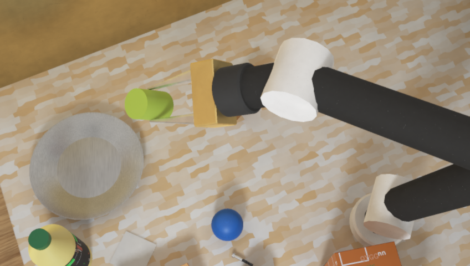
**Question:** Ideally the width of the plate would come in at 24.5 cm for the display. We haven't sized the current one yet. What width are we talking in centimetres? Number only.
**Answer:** 21.1

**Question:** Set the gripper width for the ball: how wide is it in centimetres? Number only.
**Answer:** 5.5

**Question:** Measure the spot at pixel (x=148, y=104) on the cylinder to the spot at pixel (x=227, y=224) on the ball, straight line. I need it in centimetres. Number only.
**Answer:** 25.8

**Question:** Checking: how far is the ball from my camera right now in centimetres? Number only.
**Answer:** 94.4

